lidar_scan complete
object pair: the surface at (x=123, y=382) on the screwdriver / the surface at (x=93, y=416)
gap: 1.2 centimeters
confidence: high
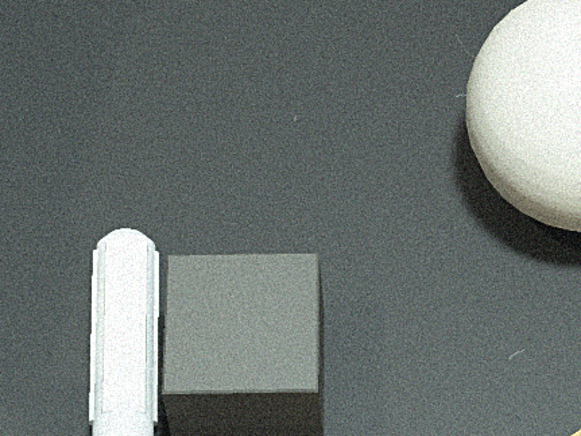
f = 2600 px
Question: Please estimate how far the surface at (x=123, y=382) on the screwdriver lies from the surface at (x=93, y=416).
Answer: According to the information above, 1.2 centimeters.

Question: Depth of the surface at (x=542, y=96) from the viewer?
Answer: It's 67.4 centimeters away.

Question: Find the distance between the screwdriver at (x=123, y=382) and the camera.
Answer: Depth: 69.1 centimeters.

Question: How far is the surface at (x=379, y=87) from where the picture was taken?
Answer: Depth: 74.9 centimeters.

